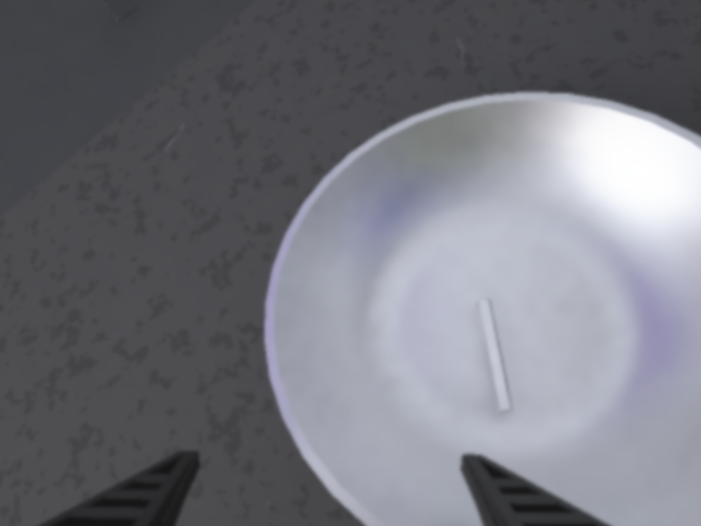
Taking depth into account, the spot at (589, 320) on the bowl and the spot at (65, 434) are 19.9 cm apart.
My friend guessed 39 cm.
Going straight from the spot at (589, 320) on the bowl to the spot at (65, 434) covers 19.9 cm.
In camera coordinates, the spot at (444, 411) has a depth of 13.7 cm.
